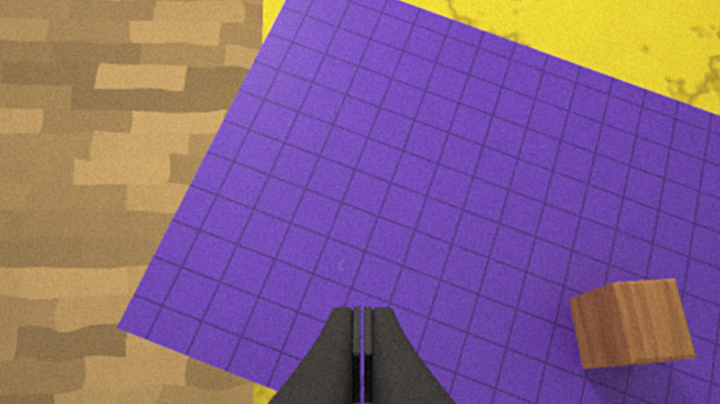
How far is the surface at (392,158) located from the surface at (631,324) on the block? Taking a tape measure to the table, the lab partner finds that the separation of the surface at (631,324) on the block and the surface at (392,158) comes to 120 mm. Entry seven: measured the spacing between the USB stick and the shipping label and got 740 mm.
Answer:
120 mm.
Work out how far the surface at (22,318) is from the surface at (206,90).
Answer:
470 mm.
